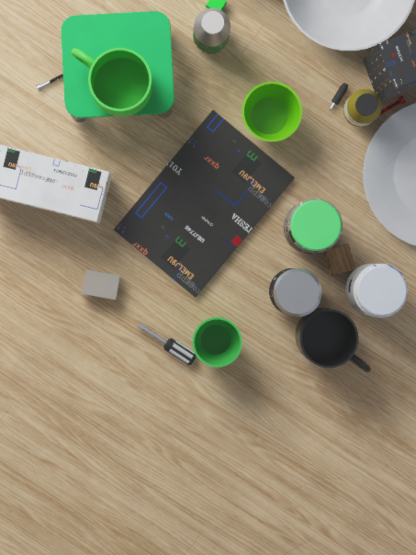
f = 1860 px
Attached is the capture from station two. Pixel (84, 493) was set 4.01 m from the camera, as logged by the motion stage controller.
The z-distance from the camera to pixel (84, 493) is 4.01 m.
